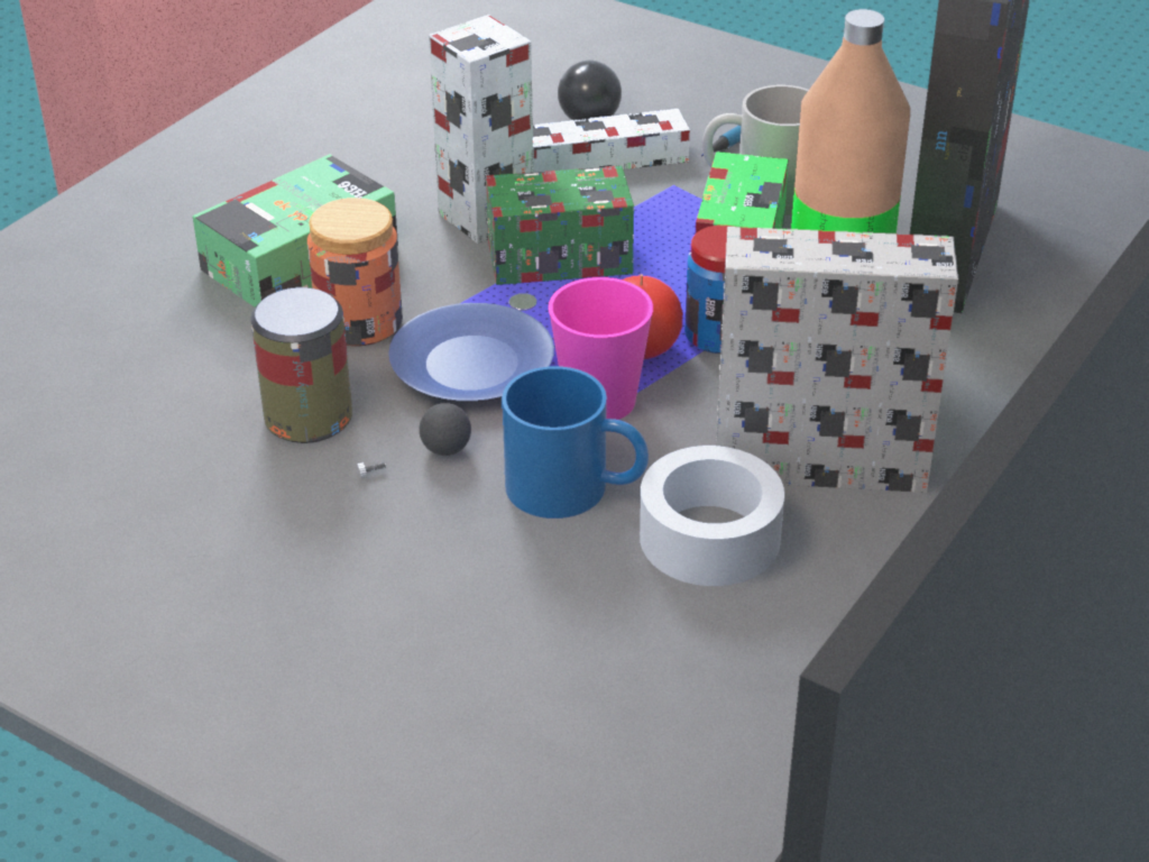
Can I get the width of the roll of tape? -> 0.11 m
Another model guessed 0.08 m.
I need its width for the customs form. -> 0.11 m
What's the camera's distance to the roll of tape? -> 1.42 m
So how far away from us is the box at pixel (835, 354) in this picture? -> 1.45 m
